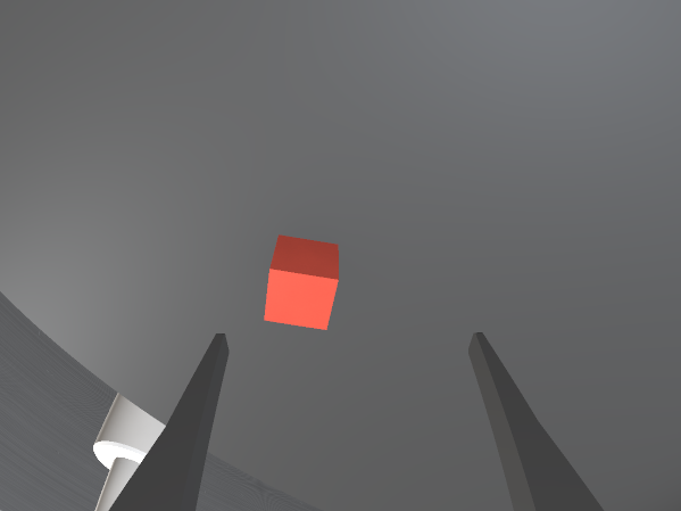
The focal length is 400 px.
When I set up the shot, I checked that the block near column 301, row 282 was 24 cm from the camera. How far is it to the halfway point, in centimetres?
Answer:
12 cm.
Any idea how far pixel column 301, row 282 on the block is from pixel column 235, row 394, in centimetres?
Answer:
18.9 cm.
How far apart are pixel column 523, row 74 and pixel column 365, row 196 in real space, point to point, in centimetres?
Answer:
13 cm.
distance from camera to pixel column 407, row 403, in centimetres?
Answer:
37.1 cm.
